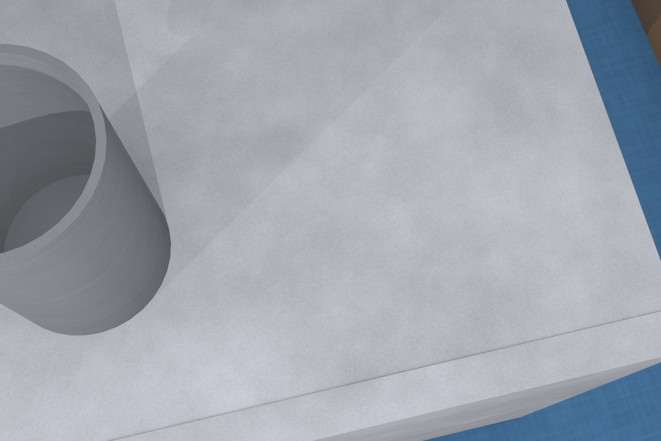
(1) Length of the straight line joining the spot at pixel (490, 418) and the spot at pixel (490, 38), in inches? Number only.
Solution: 9.7
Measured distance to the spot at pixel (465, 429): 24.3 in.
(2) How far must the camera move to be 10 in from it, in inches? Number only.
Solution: 14.3
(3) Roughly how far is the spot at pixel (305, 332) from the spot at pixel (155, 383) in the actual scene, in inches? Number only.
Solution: 2.4
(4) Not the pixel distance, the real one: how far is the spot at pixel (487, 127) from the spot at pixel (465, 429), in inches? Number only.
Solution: 12.6
